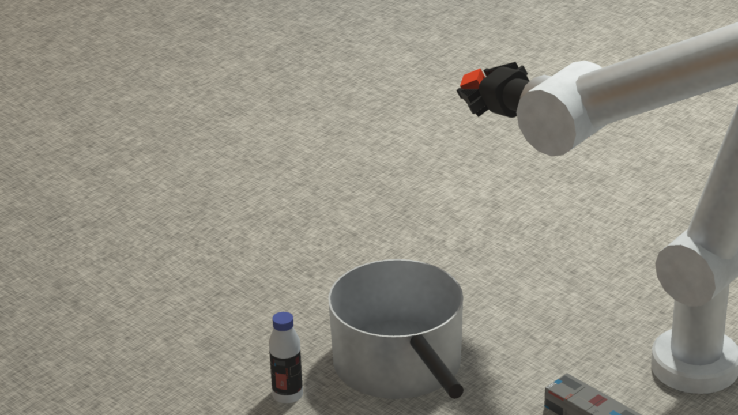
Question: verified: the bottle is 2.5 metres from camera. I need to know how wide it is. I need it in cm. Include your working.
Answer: Distance from the camera ≈ 250.0 cm (given)
Endpoints: (270, 358), (300, 356)
Size in the image = √((300 − 270)² + (358 − 356)²) = 30 px
Focal length ≈ 1760 px
Physical size = distance from the camera × size in the image ÷ focal length = 250.0 × 30 ÷ 1760 = 4.3 cm
